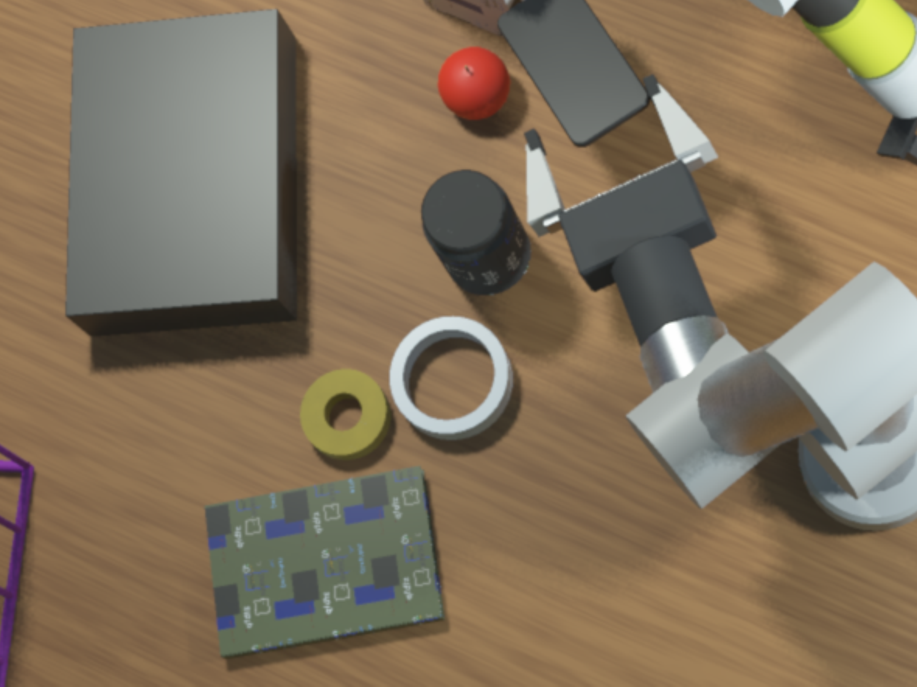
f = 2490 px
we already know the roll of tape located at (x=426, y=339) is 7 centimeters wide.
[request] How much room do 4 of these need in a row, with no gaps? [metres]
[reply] 0.28
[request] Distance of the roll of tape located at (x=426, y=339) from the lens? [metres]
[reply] 1.48
